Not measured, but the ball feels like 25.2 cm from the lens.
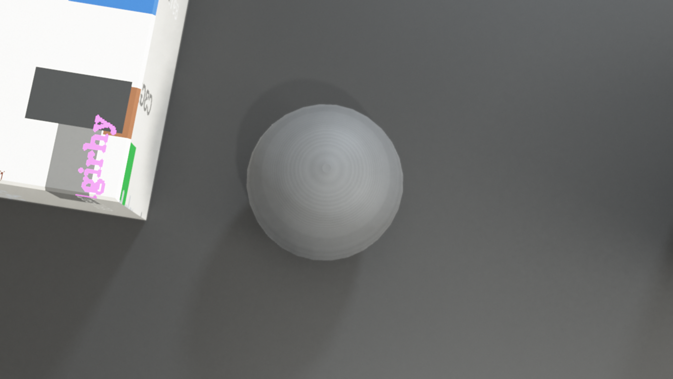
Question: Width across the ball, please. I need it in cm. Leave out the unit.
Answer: 3.8

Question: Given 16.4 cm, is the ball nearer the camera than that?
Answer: No

